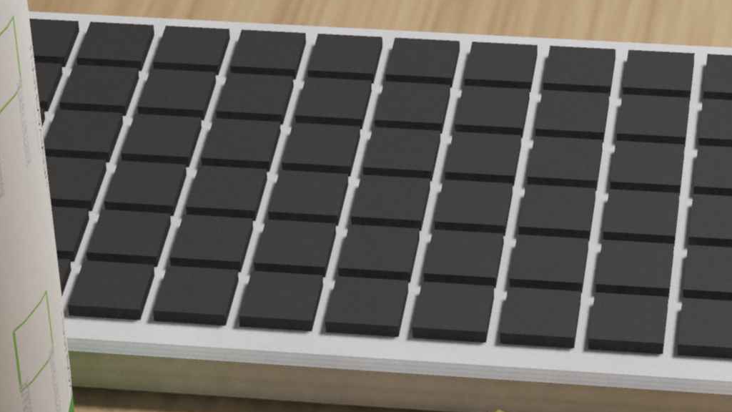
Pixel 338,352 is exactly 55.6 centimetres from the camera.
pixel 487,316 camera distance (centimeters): 55.9
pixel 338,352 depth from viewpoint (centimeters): 55.6
